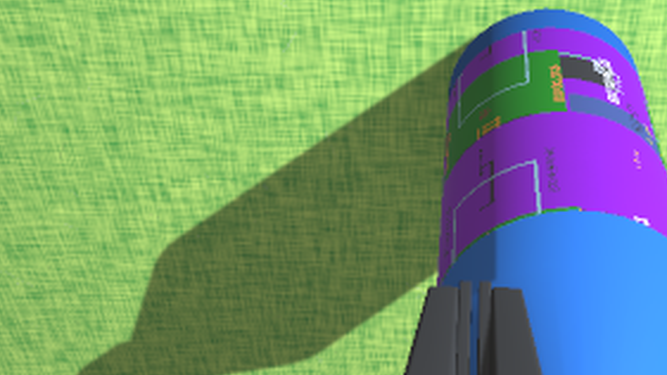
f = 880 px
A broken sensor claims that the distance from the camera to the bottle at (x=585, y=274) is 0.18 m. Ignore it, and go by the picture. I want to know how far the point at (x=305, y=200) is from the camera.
Looks like 0.359 m.
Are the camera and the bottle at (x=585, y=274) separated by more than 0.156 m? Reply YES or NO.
YES.
